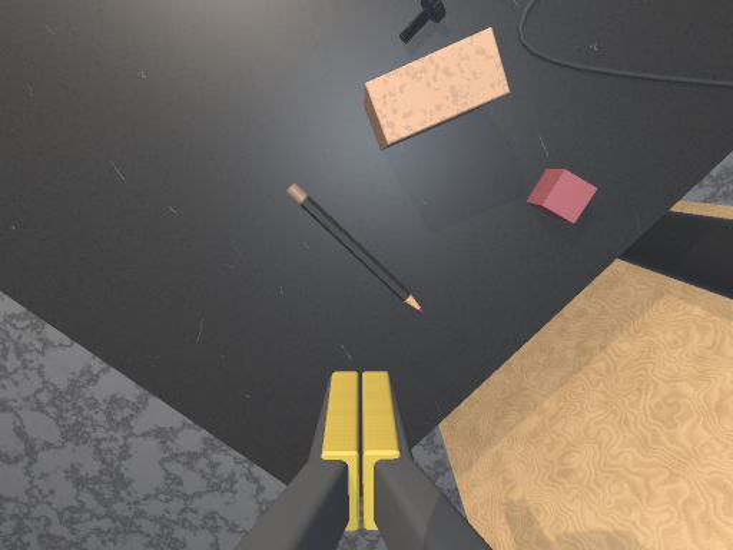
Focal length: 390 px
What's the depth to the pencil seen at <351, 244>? ~12 inches
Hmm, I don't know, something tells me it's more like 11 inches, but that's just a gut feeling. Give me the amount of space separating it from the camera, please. ~12 inches
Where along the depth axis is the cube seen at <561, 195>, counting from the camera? ~11 inches
